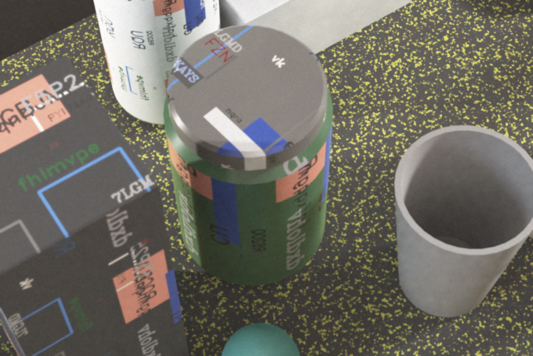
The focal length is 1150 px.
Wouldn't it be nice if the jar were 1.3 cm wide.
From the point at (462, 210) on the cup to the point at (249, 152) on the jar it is 15.3 cm.
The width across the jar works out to 7.7 cm.
